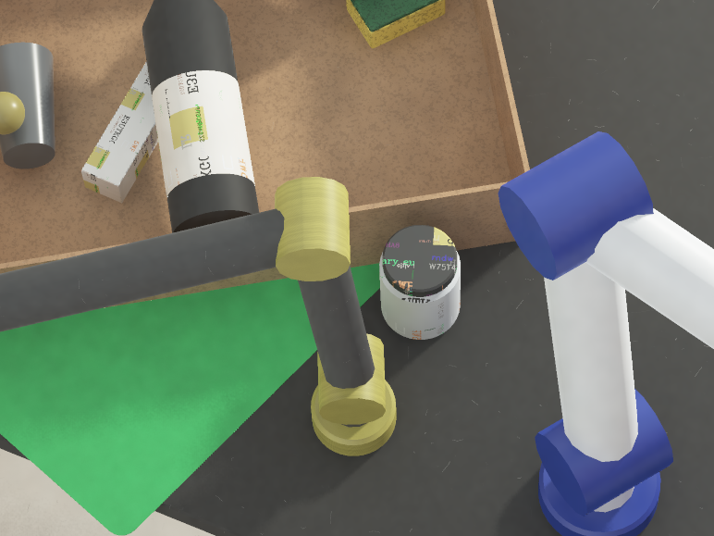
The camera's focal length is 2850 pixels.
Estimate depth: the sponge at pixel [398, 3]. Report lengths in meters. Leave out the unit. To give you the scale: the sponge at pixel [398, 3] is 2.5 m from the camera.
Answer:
2.5
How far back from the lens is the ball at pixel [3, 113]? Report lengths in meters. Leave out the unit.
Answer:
2.4
